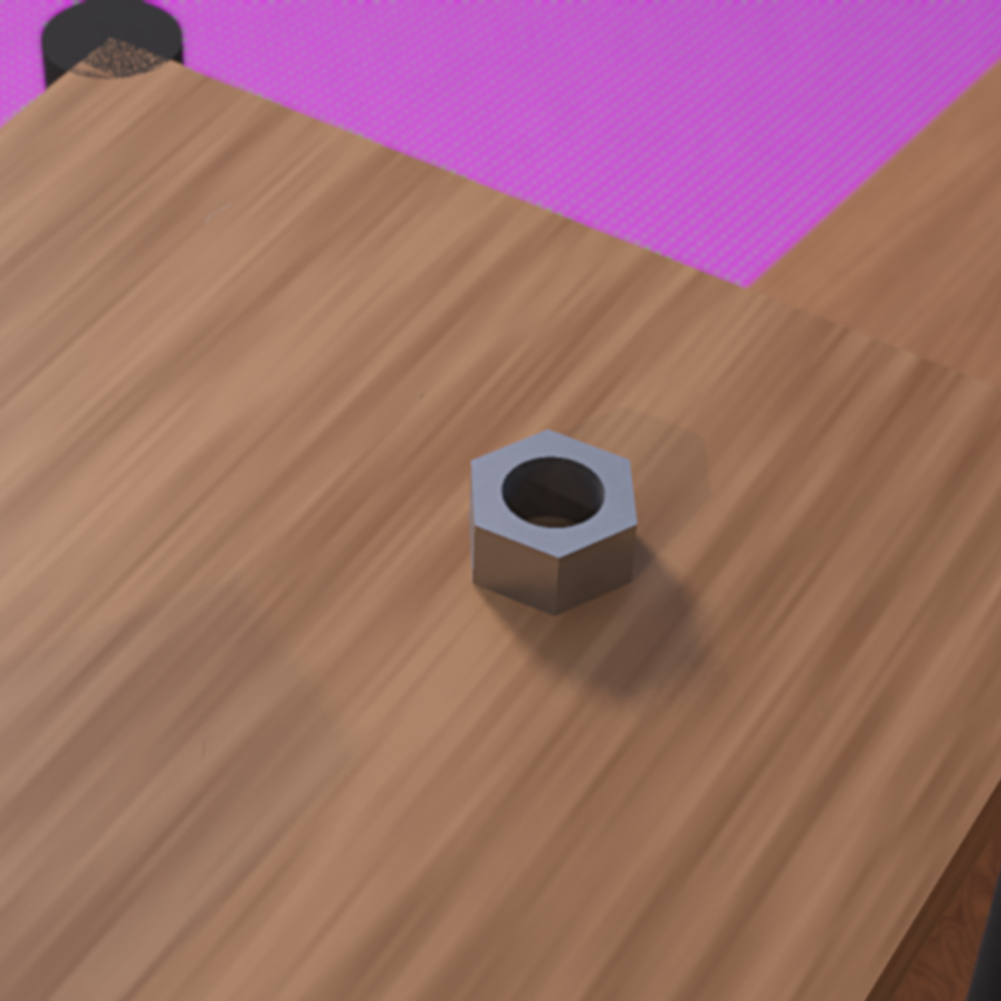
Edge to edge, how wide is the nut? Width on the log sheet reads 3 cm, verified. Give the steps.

Physical size ≈ 3.0 cm (as stated)
No estimate is needed, so the answer is 3.0 cm.
